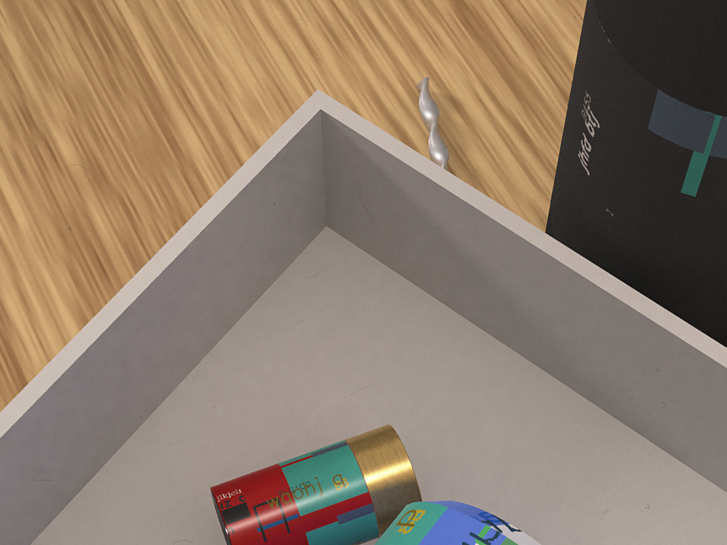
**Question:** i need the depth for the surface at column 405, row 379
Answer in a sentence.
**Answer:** The surface at column 405, row 379 has a depth from the camera of 539 mm.

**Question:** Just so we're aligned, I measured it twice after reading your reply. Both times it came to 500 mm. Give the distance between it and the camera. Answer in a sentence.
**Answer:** Measured from the camera, the surface at column 405, row 379 is 500 mm away.

